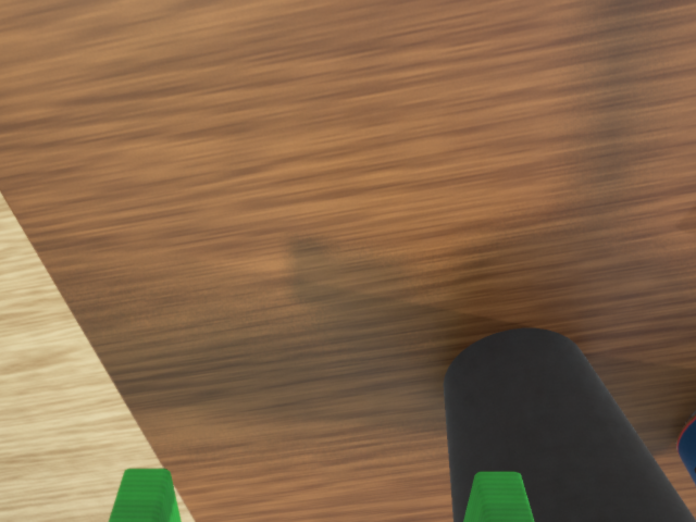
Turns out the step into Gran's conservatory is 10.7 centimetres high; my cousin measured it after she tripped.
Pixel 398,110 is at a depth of 17.4 centimetres.
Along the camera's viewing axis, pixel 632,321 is 22.7 centimetres out.
